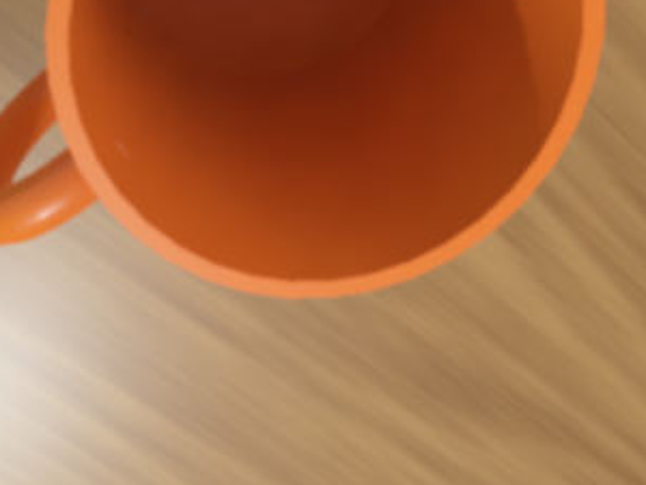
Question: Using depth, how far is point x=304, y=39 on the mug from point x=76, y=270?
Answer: 9 cm

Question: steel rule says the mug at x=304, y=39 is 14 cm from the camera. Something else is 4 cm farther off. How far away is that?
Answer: 18 cm

